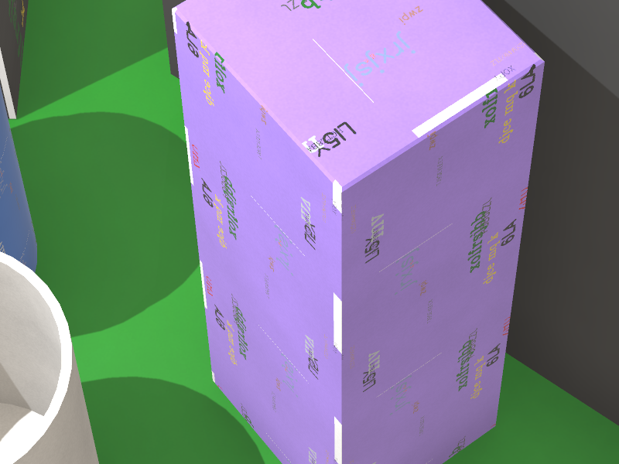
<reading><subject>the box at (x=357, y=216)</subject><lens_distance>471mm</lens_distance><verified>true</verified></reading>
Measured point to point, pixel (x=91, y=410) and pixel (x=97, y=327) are 29mm apart.
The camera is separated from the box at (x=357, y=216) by 471mm.
